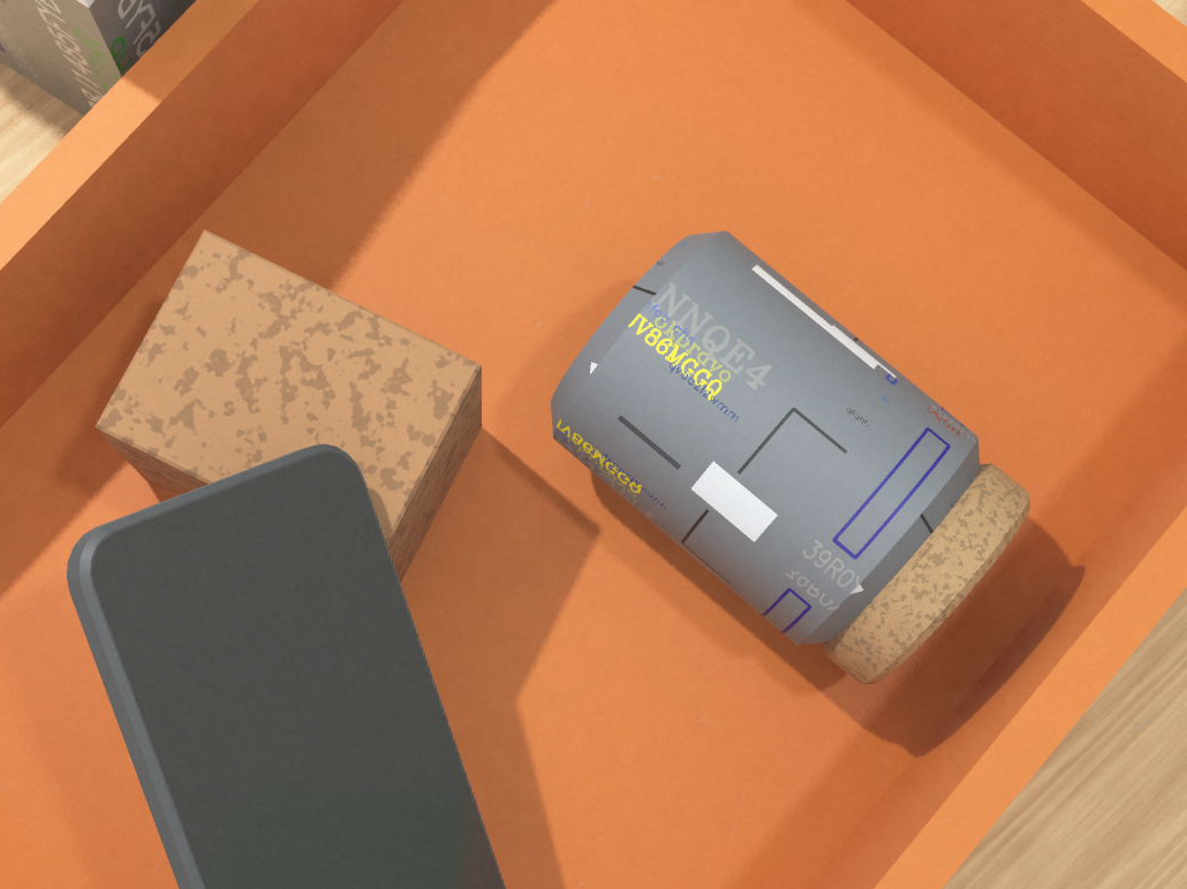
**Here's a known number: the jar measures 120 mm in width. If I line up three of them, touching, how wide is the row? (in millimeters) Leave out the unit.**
360

